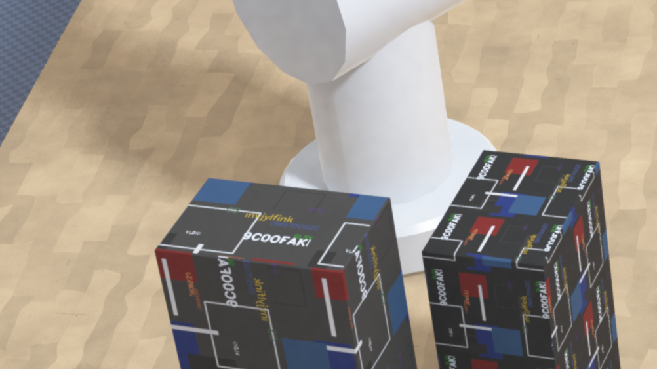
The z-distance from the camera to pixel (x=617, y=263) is 4.9 feet.
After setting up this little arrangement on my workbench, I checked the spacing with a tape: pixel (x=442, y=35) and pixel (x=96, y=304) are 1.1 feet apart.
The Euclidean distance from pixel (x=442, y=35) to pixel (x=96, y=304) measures 1.1 feet.
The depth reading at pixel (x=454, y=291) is 3.9 feet.
